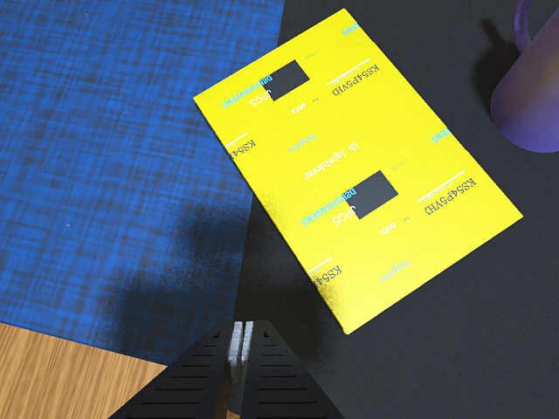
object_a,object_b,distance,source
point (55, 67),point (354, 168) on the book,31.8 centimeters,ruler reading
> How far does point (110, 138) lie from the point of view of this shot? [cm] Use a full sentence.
In camera coordinates, point (110, 138) has a depth of 38.3 centimeters.
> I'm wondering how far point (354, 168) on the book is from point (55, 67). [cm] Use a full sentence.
The direct distance between point (354, 168) on the book and point (55, 67) works out to 31.8 centimeters.
